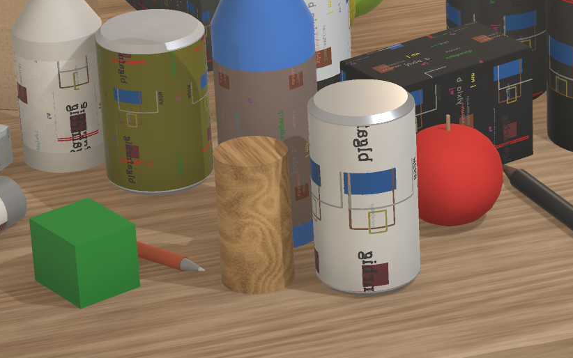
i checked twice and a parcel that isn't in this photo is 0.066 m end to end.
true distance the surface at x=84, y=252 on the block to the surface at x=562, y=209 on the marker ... 0.32 m
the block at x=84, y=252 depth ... 1.68 m
